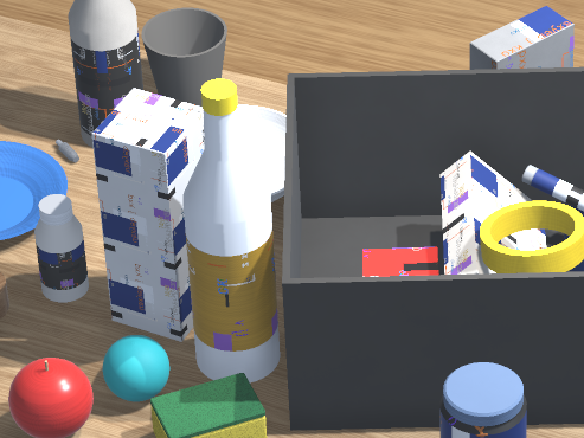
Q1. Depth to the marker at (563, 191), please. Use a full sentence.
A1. The marker at (563, 191) has a depth from the camera of 2.62 meters.

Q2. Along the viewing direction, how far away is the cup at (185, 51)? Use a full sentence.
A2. The distance between the lens and the cup at (185, 51) is 2.88 meters.

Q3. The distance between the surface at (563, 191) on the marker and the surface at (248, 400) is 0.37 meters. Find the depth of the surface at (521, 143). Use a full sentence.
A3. Measured from the camera, the surface at (521, 143) is 2.59 meters away.

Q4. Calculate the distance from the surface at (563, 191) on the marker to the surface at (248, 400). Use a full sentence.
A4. The segment joining the surface at (563, 191) on the marker and the surface at (248, 400) has a length of 0.37 meters.

